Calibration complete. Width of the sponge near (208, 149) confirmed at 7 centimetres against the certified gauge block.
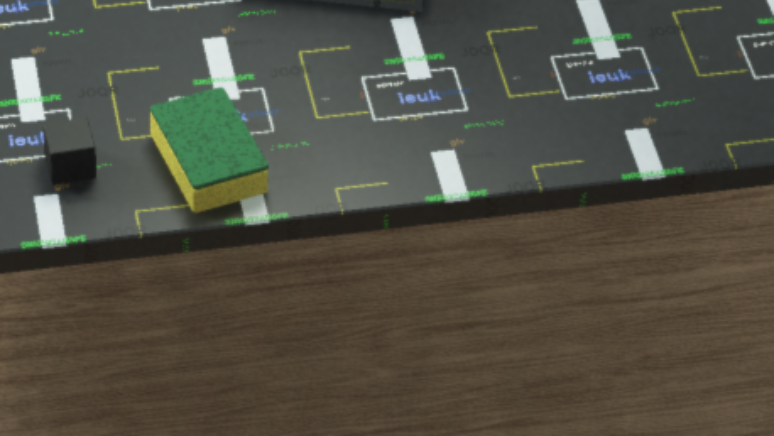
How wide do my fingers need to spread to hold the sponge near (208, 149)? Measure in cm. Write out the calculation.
True span = 7.0 cm (as stated)
There's nothing to calculate: the width is 7.0 cm.
